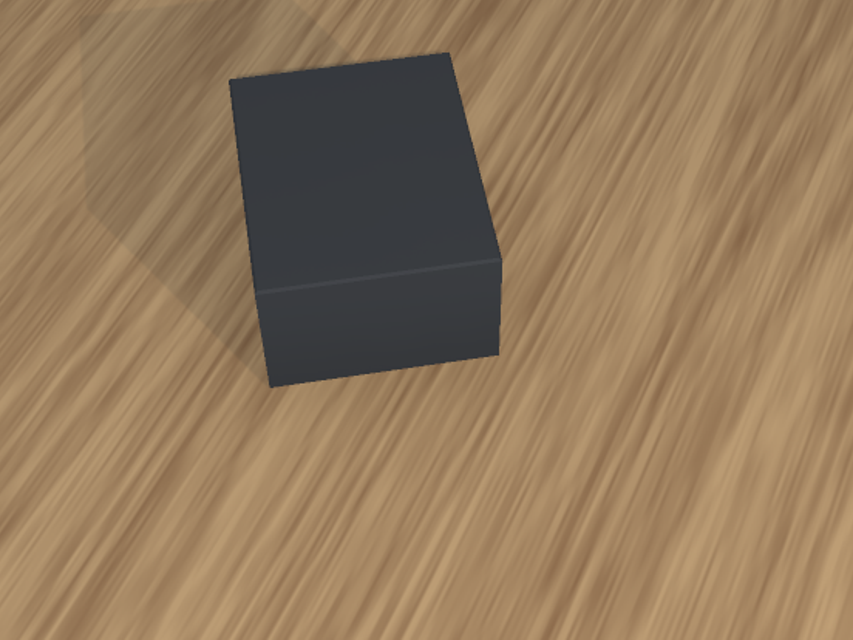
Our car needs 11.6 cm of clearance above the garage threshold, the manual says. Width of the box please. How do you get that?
Depth ≈ 44.4 cm
Edges: (247, 234), (486, 200)
Span in pixels = √((486 - 247)² + (234 - 200)²) = 241 px
Focal length ≈ 1560 px
Physical span = depth × span in pixels / focal length = 44.4 × 241 / 1560 = 6.9 cm
